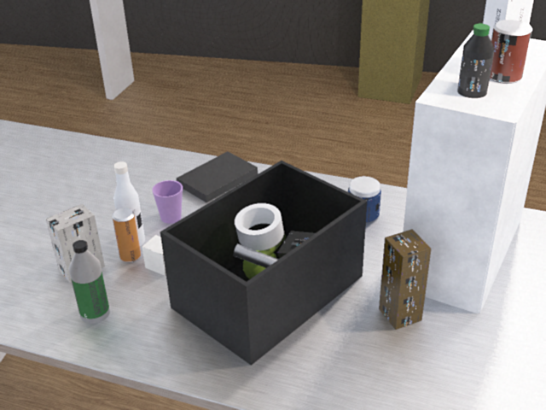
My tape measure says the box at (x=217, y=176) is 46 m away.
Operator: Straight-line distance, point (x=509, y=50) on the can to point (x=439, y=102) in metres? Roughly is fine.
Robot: 0.2 m
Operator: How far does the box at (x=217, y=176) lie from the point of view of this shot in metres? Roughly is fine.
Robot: That 46 m doesn't fit this picture. I'd estimate 2.1 m.
